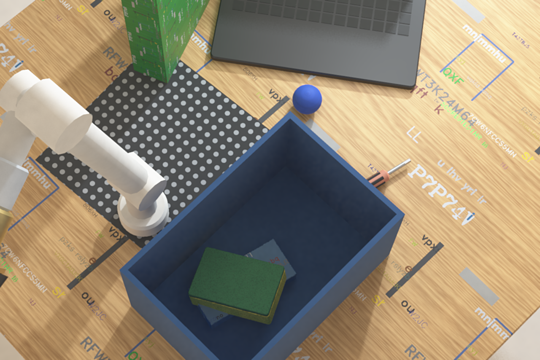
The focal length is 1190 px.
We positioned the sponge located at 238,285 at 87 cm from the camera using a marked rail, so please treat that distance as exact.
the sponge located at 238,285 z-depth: 87 cm
